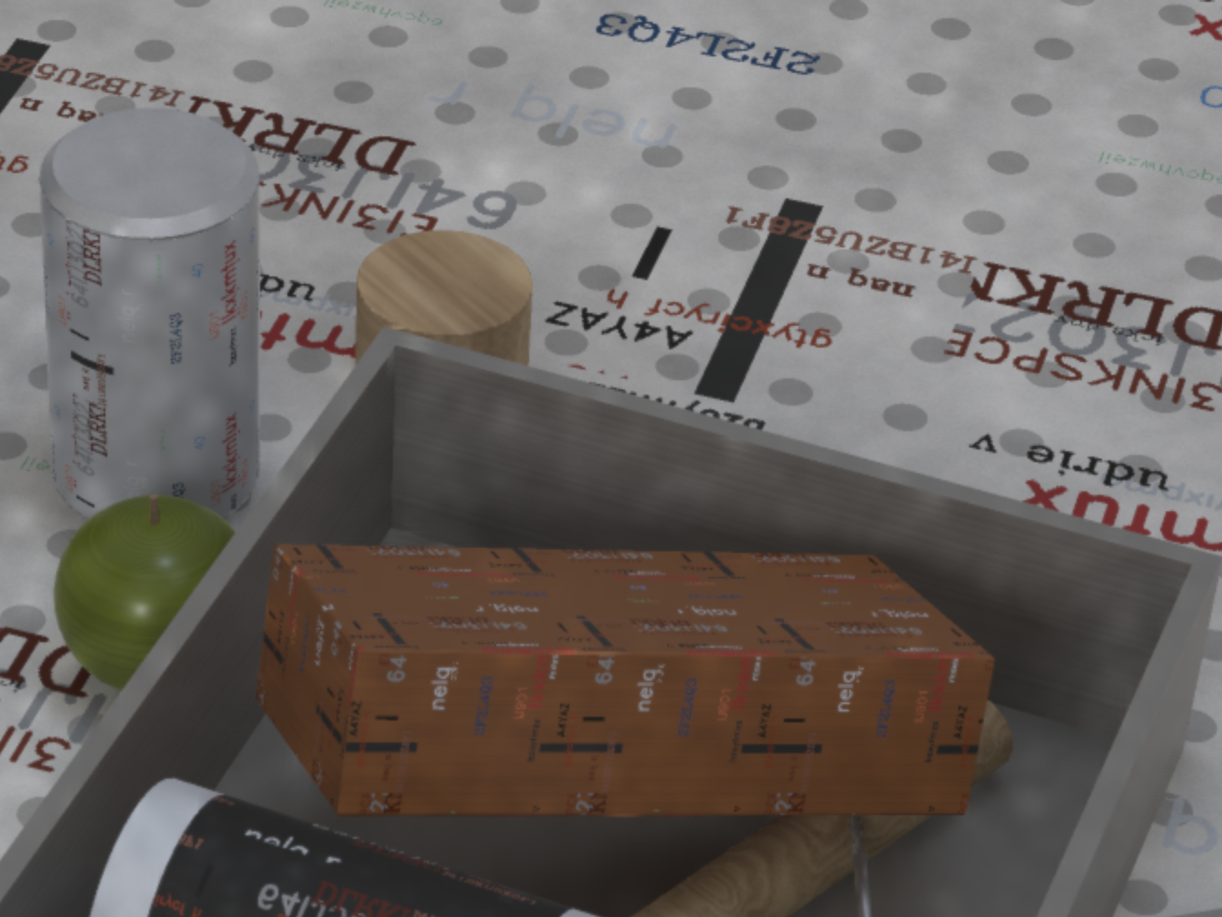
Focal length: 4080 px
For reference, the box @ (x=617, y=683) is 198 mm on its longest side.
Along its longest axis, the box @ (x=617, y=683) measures 198 mm.
